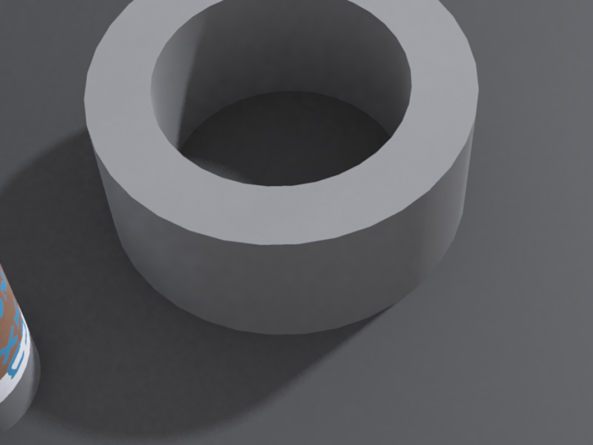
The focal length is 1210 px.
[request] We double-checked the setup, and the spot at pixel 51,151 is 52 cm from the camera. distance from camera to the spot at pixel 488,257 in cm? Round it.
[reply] approximately 48 cm
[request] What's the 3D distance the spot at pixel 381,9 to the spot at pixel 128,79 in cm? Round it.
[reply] approximately 10 cm
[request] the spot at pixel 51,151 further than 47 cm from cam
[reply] yep
